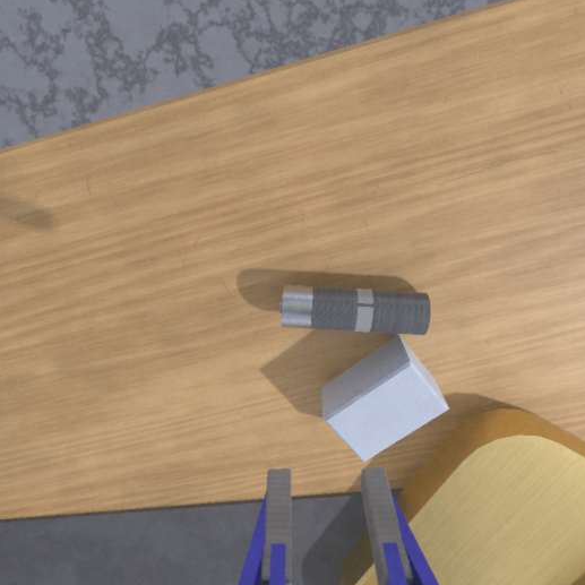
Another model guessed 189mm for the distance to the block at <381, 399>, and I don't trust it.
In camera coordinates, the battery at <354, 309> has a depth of 222mm.
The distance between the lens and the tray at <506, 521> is 282mm.
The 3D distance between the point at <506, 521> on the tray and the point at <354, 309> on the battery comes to 173mm.
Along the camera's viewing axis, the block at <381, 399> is 226mm out.
